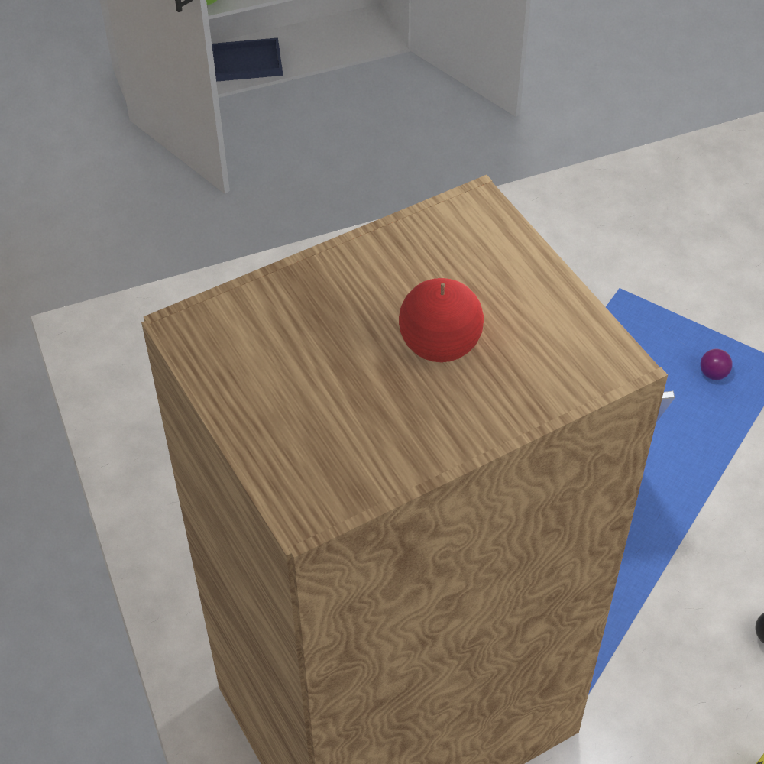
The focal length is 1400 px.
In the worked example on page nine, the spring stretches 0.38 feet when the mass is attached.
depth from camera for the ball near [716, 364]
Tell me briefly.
Roughly 5.8 feet from the viewpoint.
